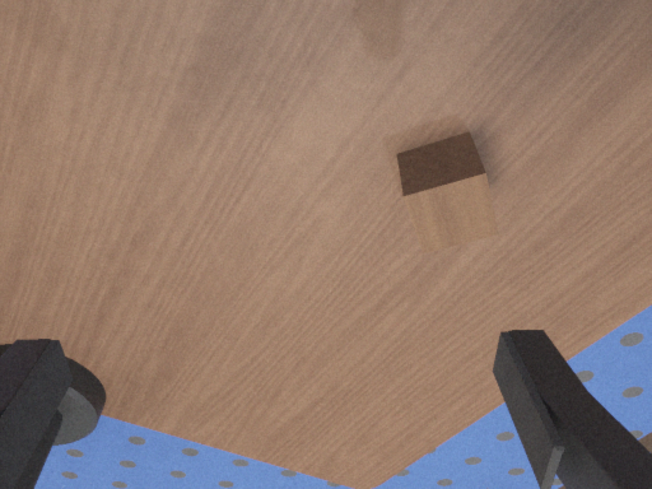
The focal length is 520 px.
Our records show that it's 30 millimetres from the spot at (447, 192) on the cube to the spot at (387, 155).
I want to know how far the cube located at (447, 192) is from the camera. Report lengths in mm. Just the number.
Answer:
159
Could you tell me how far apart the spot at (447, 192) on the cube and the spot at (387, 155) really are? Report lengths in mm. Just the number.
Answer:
30
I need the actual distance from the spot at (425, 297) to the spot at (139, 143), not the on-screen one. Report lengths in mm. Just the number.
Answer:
130
